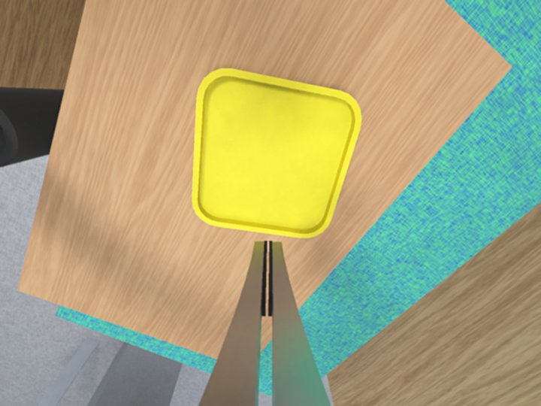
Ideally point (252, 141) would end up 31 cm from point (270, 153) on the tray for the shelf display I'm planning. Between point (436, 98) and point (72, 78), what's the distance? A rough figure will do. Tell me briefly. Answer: 42 cm
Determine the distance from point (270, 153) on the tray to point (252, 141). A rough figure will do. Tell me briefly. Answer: Around 3 cm.
